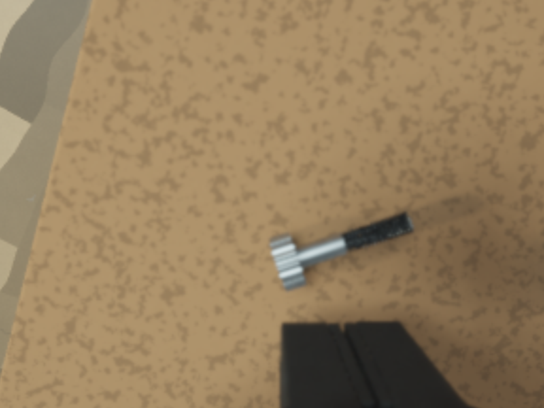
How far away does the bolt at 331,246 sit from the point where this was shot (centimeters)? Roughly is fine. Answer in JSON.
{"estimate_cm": 14}
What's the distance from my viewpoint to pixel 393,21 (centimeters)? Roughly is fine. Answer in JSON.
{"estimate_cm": 14}
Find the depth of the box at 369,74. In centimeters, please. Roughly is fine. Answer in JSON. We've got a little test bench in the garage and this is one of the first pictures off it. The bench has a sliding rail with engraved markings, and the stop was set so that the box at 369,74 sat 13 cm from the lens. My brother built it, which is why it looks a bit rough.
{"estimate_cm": 13}
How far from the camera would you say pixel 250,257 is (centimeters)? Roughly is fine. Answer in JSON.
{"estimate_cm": 14}
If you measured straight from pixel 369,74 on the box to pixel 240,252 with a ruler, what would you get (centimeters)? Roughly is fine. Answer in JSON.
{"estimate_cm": 4}
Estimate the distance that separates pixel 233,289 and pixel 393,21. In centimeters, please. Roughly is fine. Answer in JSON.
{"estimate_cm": 6}
